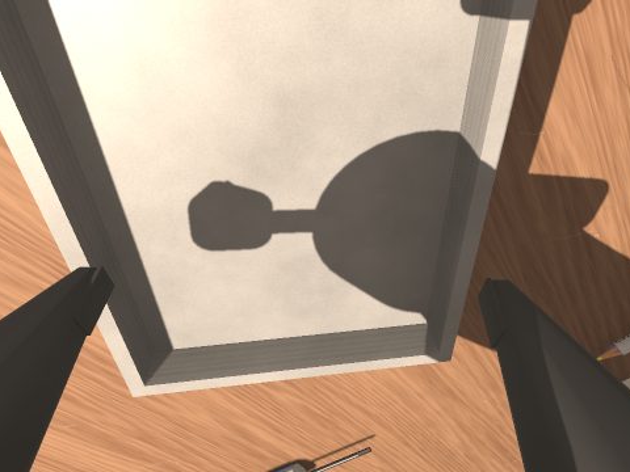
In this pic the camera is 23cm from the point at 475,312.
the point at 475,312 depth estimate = 23cm
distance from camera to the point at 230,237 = 18.2cm
